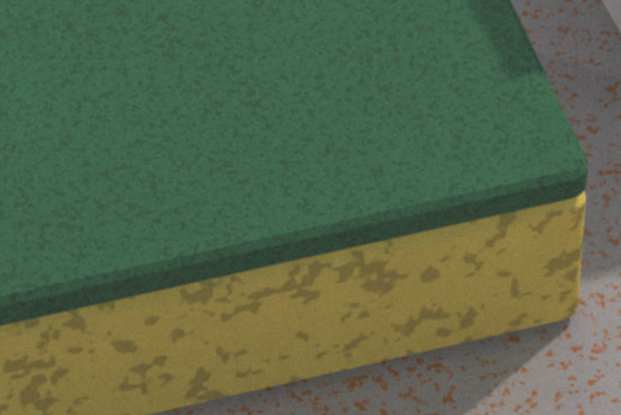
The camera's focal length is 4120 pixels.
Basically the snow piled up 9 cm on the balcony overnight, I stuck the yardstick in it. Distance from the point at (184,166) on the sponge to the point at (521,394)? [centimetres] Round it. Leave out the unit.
6
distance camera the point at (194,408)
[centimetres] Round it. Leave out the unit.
61
